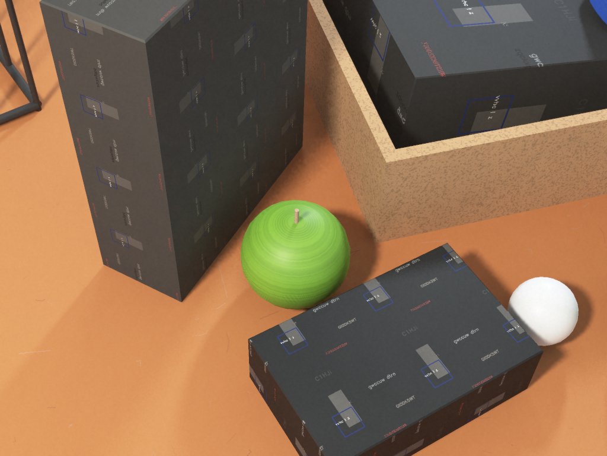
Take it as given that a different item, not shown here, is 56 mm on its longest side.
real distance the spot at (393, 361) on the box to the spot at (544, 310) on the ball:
96 mm
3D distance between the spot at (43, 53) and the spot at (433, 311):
381 mm
